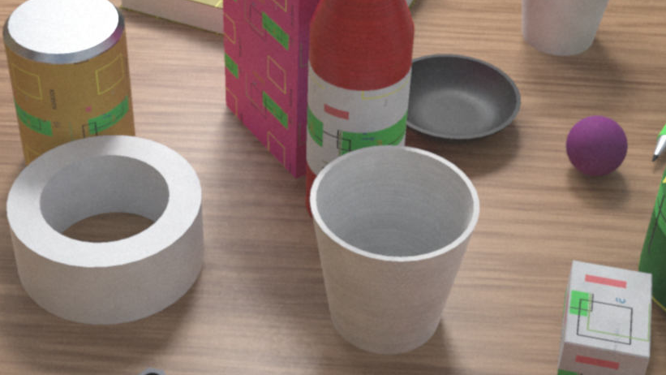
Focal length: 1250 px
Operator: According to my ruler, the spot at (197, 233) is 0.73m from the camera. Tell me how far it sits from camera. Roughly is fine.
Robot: 0.73m
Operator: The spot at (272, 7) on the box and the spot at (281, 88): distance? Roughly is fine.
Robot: approx. 0.06m
